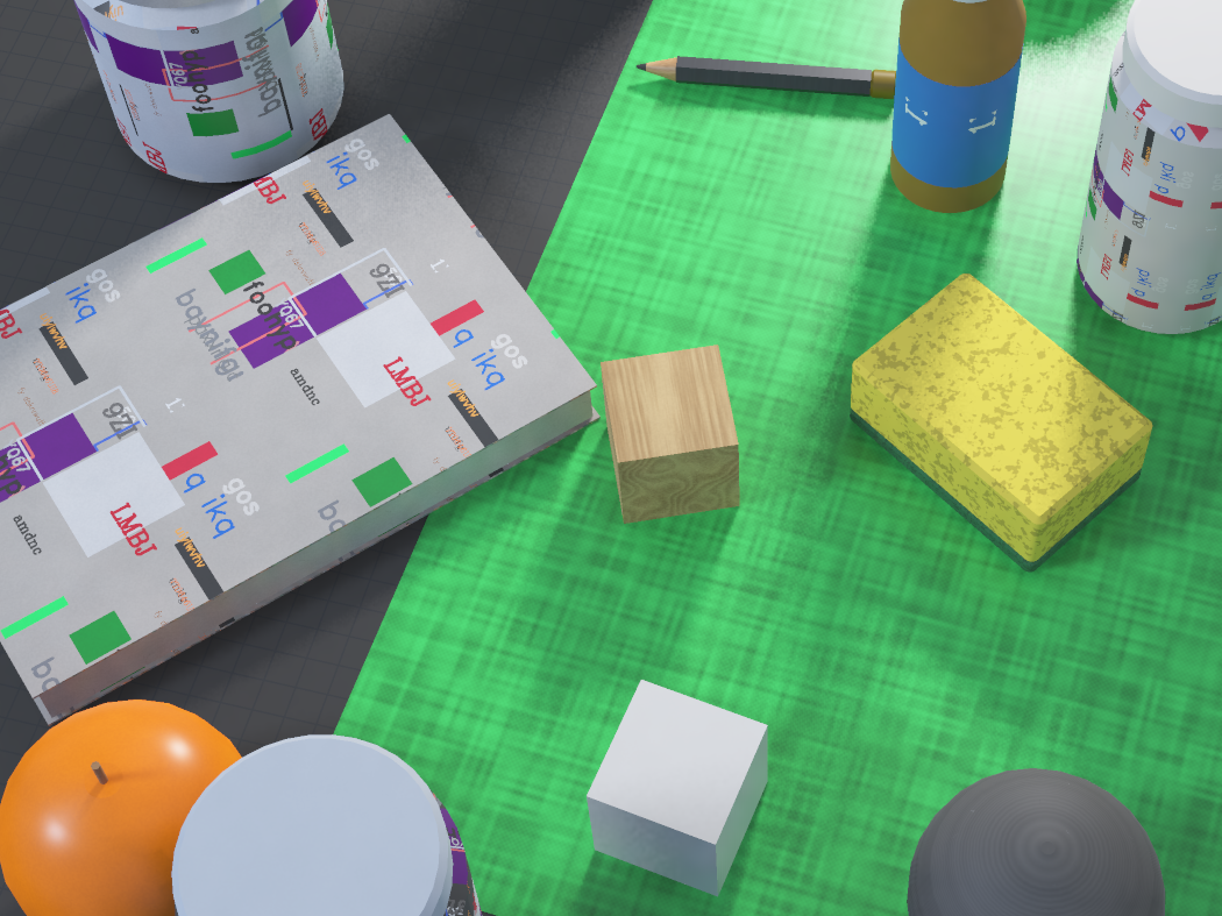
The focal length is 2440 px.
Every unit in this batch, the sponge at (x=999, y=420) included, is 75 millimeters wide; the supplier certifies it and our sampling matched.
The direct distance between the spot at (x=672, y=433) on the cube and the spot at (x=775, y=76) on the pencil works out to 213 millimeters.
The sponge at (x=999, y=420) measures 75 millimeters across.
